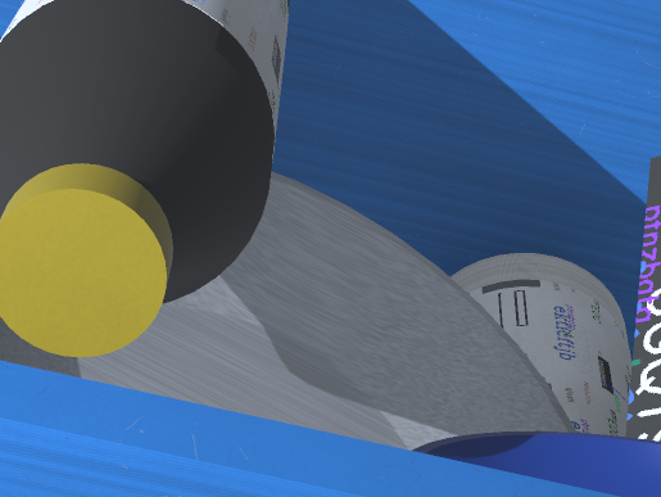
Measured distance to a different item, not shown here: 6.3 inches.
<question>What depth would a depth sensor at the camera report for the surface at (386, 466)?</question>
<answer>Around 12.1 inches</answer>
